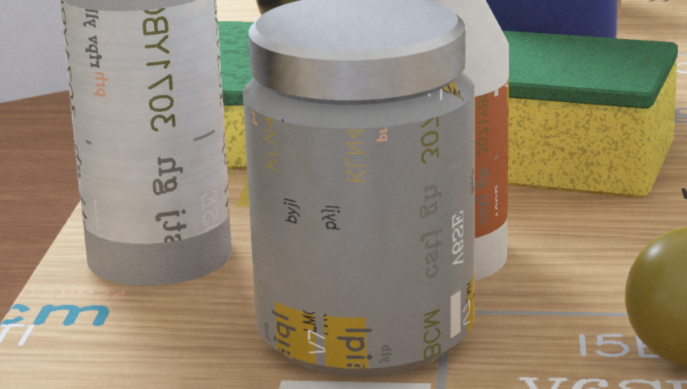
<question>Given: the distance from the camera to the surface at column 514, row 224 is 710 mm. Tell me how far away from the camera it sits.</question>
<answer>710 mm.</answer>
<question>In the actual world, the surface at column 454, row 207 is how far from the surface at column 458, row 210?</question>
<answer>3 mm.</answer>
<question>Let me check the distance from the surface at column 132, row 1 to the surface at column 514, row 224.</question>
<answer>203 mm.</answer>
